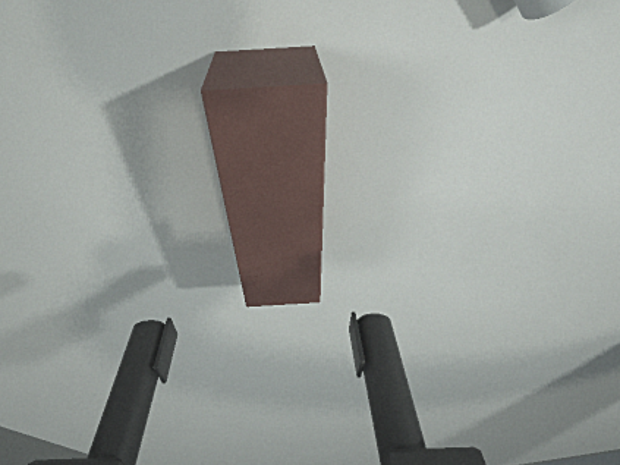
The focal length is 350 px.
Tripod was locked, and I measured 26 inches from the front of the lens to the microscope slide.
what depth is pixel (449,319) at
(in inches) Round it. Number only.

12

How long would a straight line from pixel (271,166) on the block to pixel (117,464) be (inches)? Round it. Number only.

4

